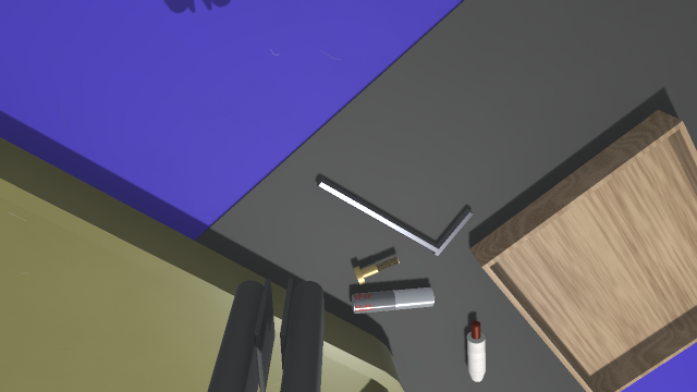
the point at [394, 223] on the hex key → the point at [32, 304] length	0.181 metres
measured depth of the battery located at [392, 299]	0.289 metres
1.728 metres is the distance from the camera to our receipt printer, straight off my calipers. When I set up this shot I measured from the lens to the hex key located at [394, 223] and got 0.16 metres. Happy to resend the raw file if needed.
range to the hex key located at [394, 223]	0.16 metres
